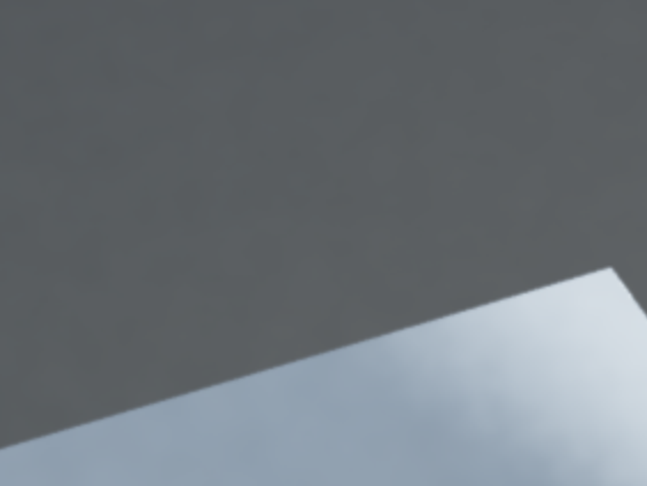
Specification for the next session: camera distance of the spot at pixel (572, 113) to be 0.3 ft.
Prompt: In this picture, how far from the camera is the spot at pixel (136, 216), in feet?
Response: 8.7 ft

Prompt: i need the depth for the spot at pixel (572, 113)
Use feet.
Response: 9 ft

